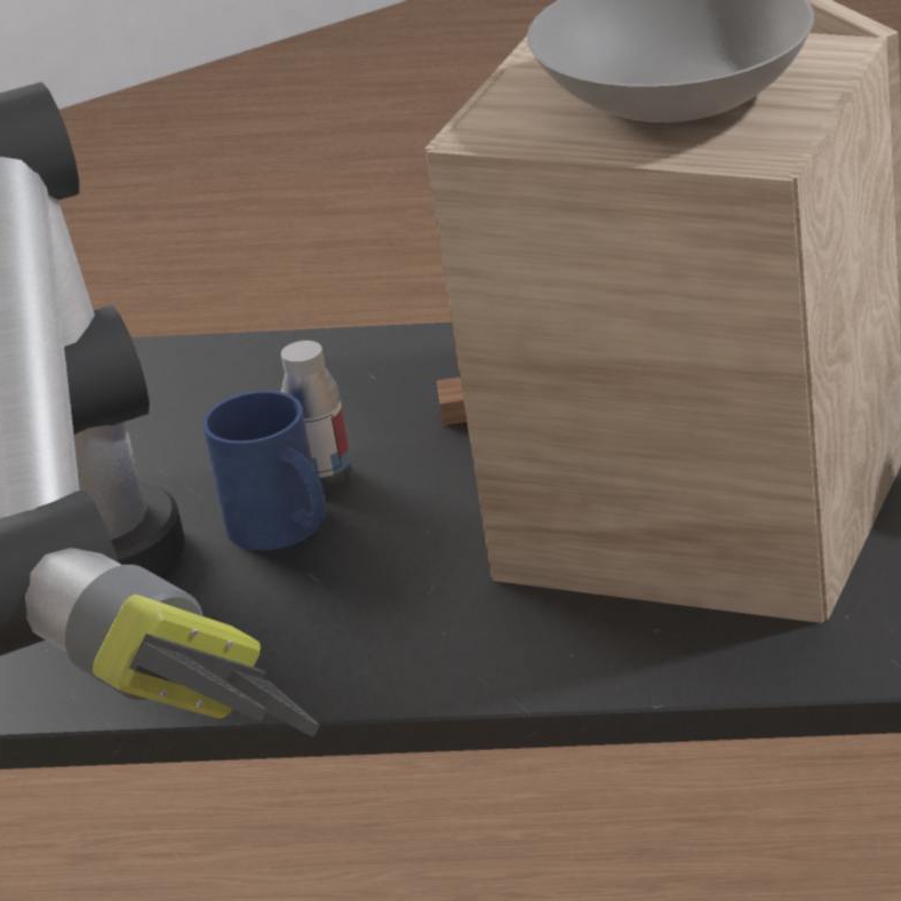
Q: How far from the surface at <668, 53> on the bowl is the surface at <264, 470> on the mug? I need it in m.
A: 0.42 metres
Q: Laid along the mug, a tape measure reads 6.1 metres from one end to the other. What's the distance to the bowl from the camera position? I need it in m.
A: 1.75 metres
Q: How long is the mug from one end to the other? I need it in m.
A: I think there's been a mix-up: it looks like 0.12 metres, not 6.1 metres.
